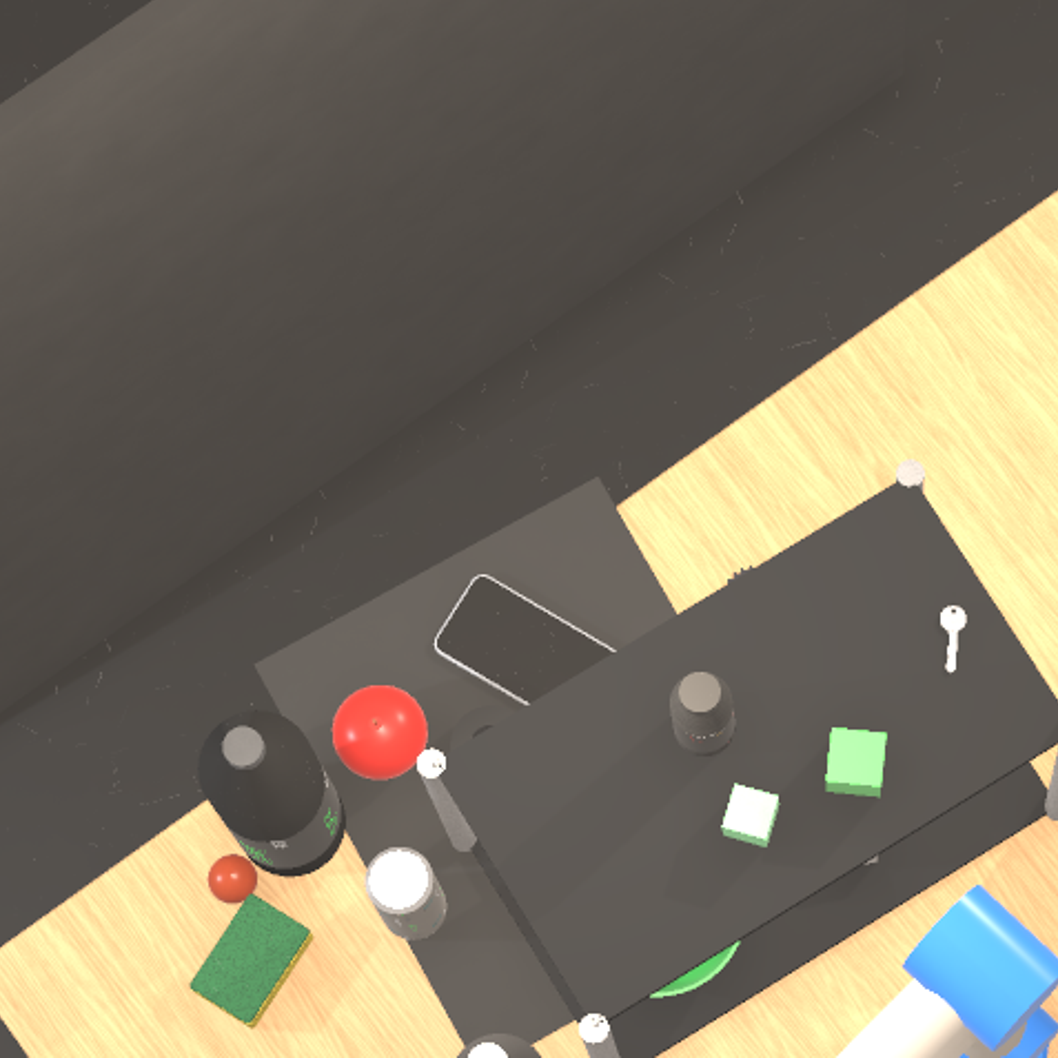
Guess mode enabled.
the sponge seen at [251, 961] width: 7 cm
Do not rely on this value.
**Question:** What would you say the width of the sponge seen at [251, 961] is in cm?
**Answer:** 6 cm

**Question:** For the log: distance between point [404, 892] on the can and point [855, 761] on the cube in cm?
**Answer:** 41 cm

